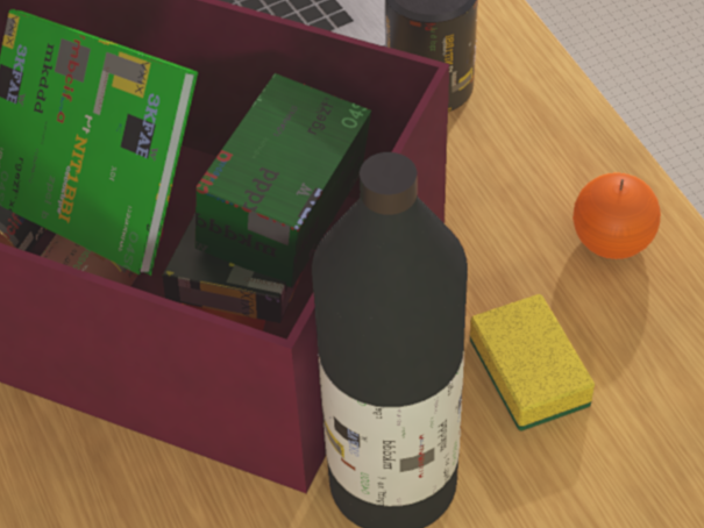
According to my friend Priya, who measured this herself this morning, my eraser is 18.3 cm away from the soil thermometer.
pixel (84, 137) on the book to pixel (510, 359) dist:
33.1 cm
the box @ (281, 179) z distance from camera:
100.1 cm
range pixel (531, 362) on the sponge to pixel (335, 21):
39.7 cm
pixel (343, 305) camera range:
82.4 cm
